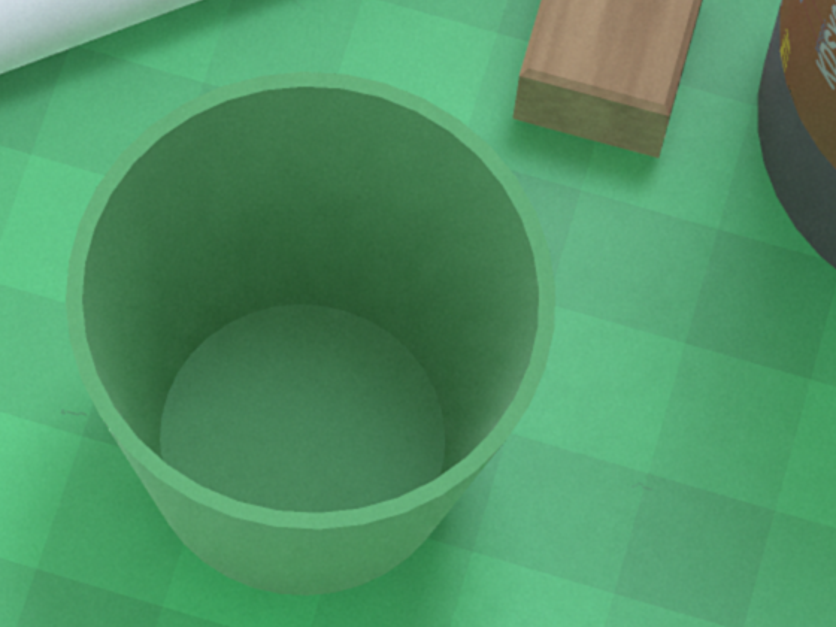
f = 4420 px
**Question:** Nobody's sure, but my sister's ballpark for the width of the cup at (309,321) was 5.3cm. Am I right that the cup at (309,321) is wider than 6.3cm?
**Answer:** yes

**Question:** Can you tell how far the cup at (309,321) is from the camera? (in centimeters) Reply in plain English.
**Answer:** In camera coordinates, the cup at (309,321) has a depth of 88.5cm.

